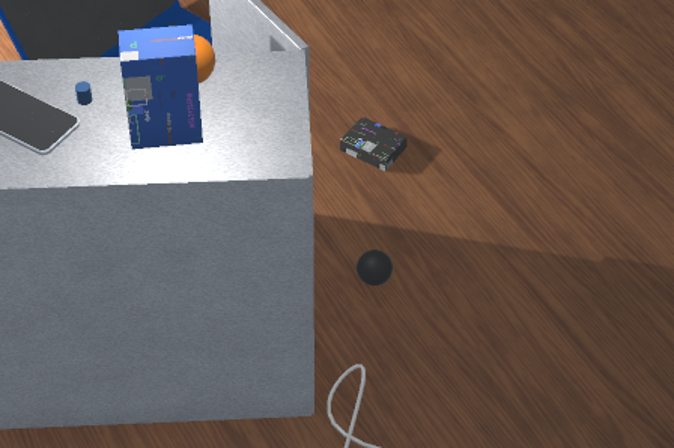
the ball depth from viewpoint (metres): 2.4
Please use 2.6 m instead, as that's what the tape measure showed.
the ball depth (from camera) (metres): 2.6
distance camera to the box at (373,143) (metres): 2.8
